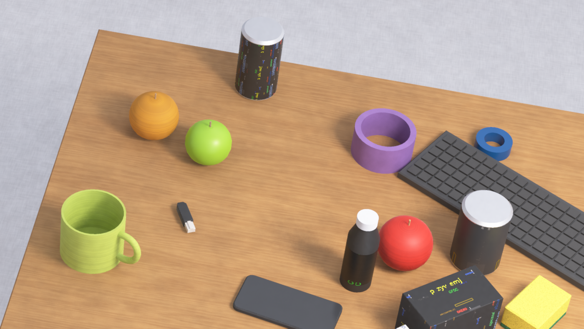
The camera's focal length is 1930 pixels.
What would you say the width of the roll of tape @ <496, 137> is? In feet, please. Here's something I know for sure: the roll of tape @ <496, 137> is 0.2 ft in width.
From what you told me, 0.2 ft.

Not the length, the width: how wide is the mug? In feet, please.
0.3 ft wide.

